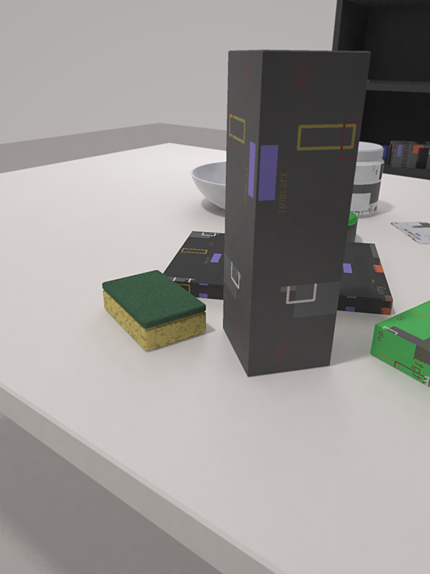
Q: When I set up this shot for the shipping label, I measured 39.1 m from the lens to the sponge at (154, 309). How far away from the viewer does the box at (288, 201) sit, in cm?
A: About 30.4cm.
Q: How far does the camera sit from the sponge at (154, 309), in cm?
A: It looks closer to 39.1cm, so I'd double-check that 39.1 m.
